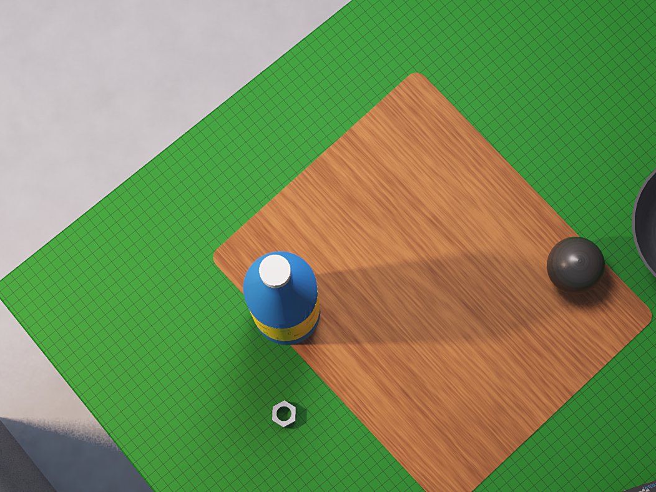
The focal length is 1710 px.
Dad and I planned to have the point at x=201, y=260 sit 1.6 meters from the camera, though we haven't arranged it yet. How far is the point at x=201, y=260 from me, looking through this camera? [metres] 1.96
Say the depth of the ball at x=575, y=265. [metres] 1.88
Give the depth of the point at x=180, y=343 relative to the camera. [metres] 1.94
